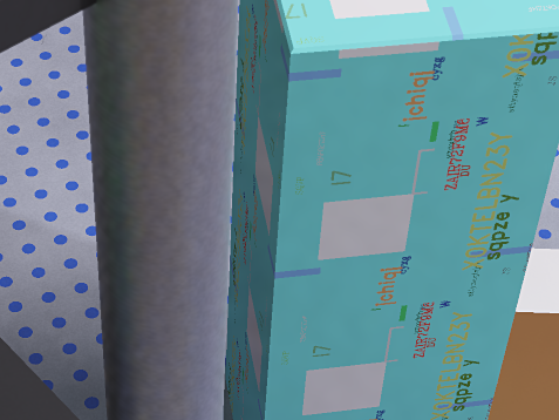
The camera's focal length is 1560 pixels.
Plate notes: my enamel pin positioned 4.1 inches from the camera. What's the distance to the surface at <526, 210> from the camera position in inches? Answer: 15.2 inches.
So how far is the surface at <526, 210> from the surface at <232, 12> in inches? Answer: 7.4 inches.
